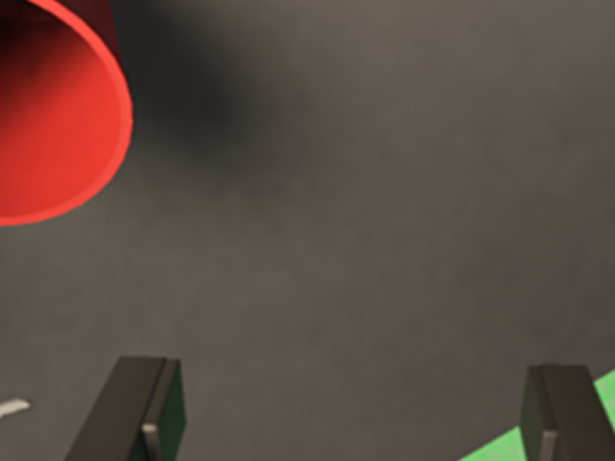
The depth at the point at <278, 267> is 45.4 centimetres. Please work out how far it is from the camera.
It's 45.4 centimetres.
